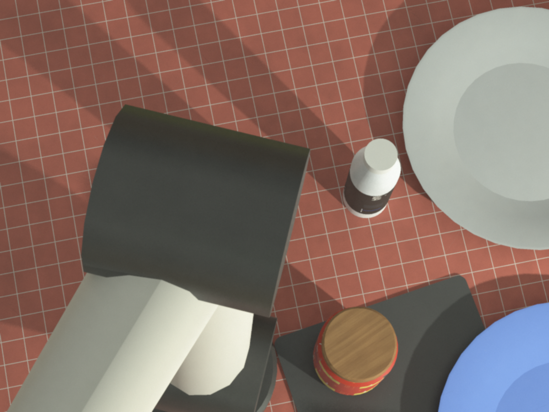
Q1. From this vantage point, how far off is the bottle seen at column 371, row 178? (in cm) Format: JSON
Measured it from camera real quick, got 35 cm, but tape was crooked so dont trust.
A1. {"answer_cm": 111.9}

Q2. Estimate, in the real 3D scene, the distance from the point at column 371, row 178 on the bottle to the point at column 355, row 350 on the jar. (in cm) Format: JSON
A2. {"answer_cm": 15.8}

